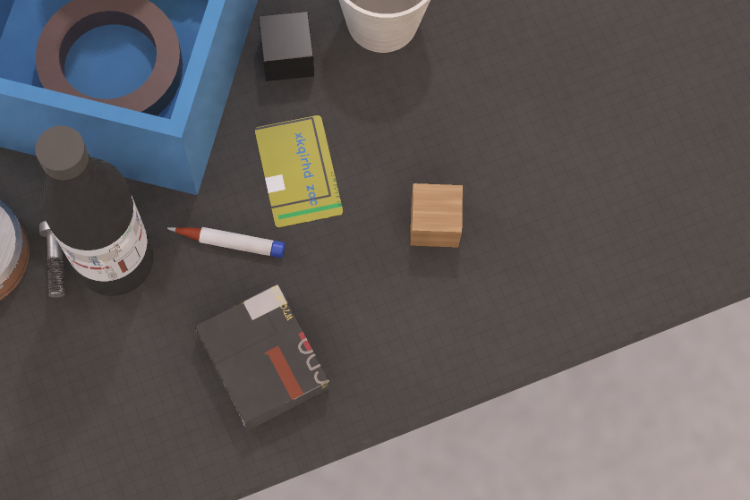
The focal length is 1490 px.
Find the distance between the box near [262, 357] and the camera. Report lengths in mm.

1095mm.

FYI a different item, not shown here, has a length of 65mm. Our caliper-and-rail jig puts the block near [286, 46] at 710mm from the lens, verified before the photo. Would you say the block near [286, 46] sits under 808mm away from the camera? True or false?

True.

